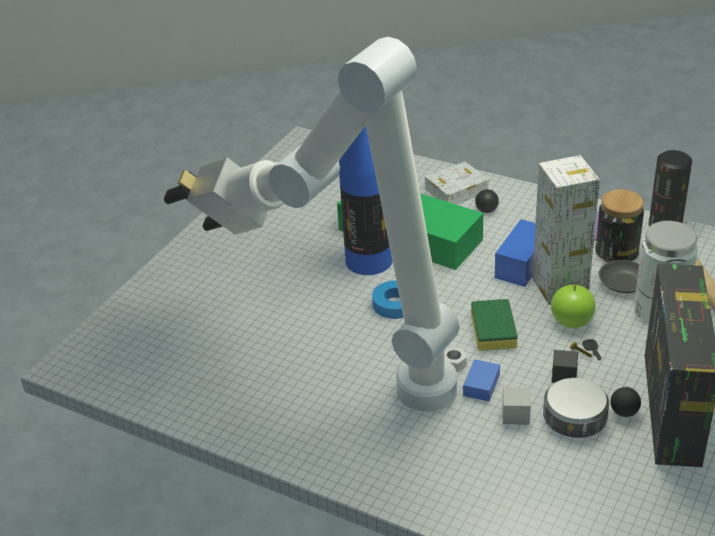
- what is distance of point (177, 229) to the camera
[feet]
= 11
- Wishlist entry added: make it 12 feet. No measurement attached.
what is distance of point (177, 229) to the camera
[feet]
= 11
